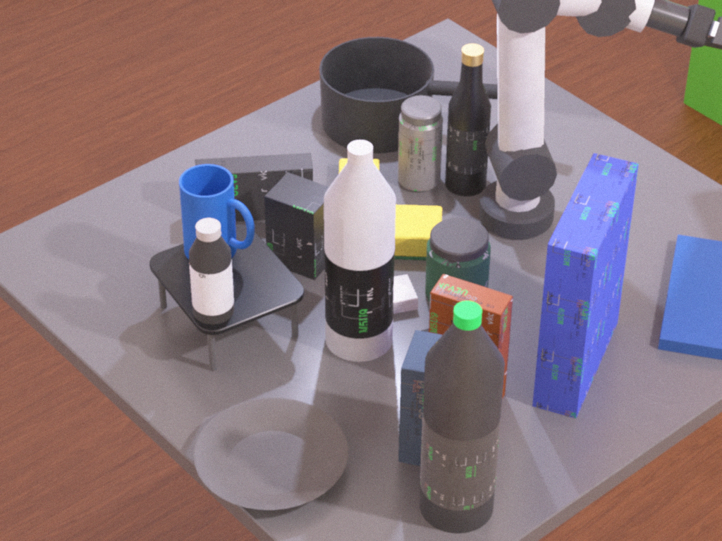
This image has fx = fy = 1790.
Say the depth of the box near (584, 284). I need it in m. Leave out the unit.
2.09
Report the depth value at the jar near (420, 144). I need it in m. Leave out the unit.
2.52
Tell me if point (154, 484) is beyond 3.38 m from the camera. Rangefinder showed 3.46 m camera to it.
Yes
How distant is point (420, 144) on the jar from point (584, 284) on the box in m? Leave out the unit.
0.53
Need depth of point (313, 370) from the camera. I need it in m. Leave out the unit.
2.45
